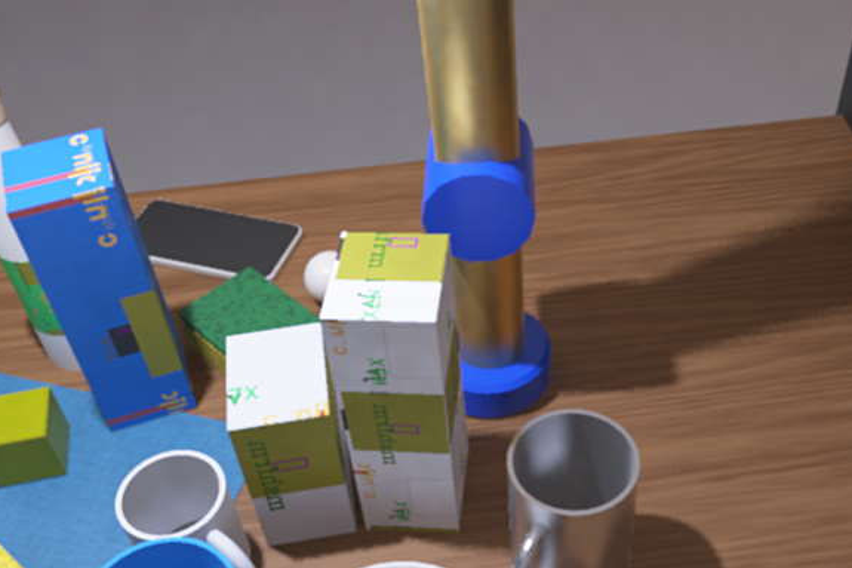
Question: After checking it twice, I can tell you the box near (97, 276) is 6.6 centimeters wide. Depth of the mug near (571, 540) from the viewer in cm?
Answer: roughly 59 centimeters

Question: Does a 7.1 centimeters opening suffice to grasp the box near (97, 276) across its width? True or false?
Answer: true

